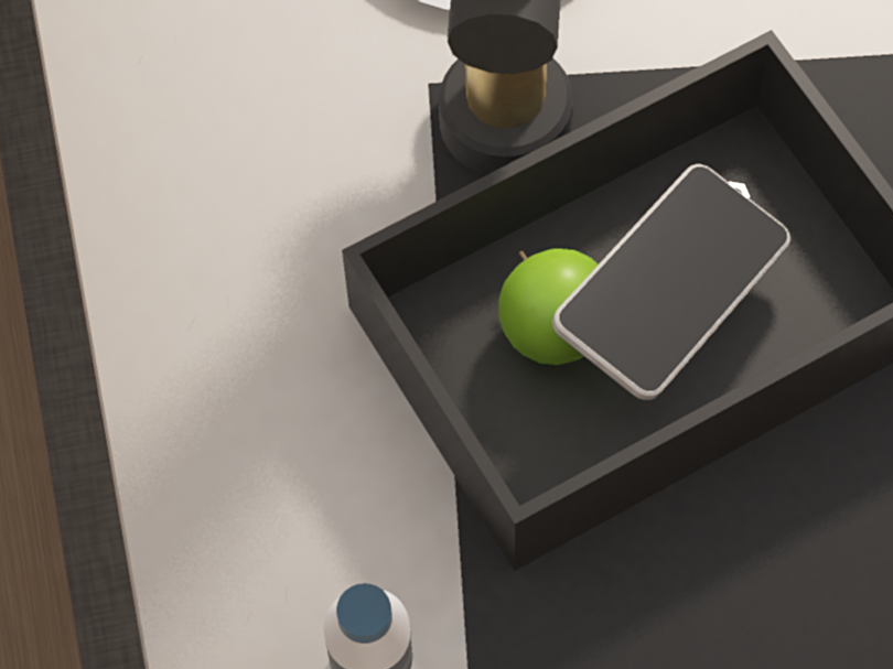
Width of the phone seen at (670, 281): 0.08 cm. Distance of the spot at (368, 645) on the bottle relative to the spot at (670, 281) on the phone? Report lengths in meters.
0.29 m
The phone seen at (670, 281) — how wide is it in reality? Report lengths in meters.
Roughly 0.08 m. The 0.08 cm figure must have the wrong number or unit.
